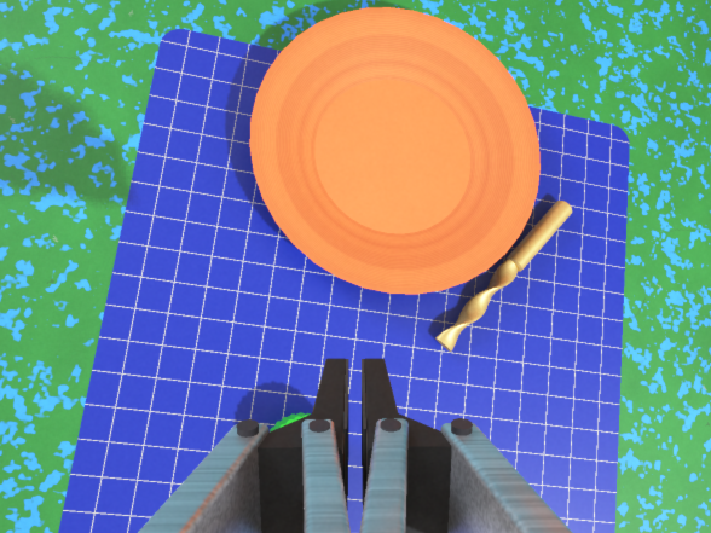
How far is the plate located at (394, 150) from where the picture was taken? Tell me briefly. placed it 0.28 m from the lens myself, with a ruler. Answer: In camera coordinates, the plate located at (394, 150) has a depth of 0.28 m.
